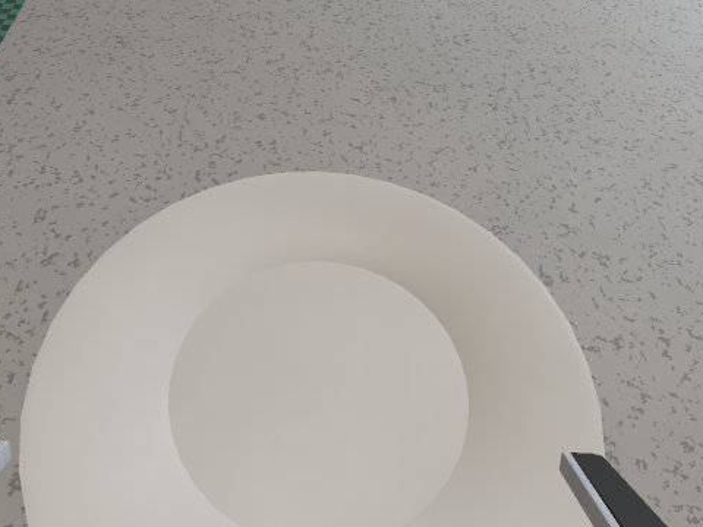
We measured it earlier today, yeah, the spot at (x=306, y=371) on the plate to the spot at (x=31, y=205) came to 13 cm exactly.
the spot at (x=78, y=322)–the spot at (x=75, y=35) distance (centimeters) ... 19
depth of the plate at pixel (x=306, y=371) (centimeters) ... 16
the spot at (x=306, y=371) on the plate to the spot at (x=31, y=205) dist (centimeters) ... 13
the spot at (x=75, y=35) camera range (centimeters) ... 27
